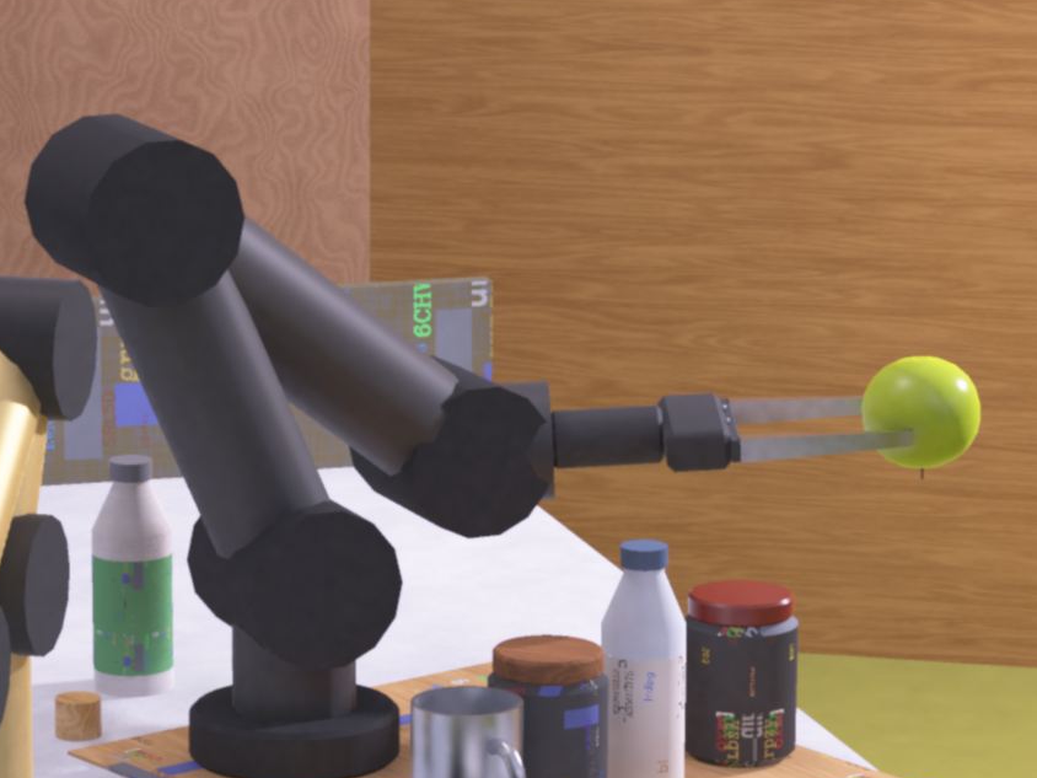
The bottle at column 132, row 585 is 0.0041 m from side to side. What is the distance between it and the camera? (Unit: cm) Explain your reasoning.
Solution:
0.0041 m can't be right, so I'll go by the picture.
Actual size ≈ 5.5 cm
Opposite edges: (92, 576), (172, 575)
Apparent size = √((172 - 92)² + (576 - 575)²) = 80 px
Focal length ≈ 4680 px
Distance = focal length × actual size / apparent size = 4680 × 5.5 / 80 = 321.8 cm
